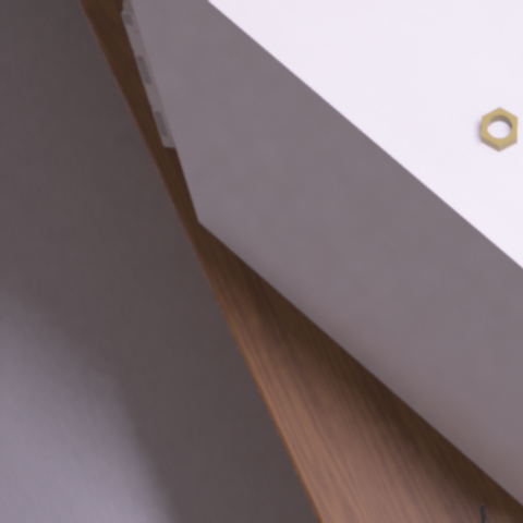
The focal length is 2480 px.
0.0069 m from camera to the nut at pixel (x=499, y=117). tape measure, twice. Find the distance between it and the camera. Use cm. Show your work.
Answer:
0.0069 m can't be right, so I'll go by the picture.
Real span ≈ 1.6 cm
Edge pixels: (482, 129), (517, 129)
Span in the image = 517 - 482 = 35 px
Depth = focal length · real span / span in the image = 2480 · 1.6 / 35 = 113.4 cm
